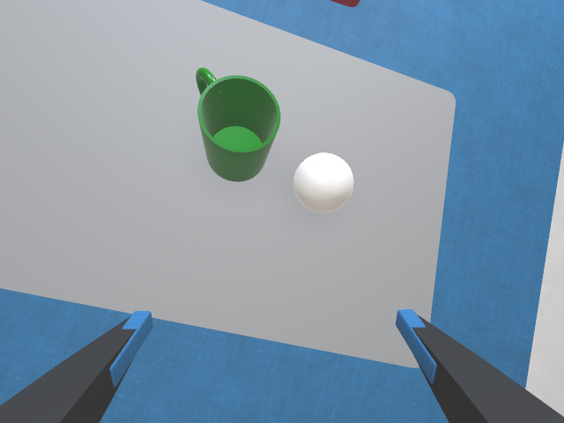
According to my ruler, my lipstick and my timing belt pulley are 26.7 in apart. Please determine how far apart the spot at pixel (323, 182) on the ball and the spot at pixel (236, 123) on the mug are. 5.1 in
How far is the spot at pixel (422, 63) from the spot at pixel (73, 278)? 20.5 in
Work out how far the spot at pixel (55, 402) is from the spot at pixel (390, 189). 14.4 in
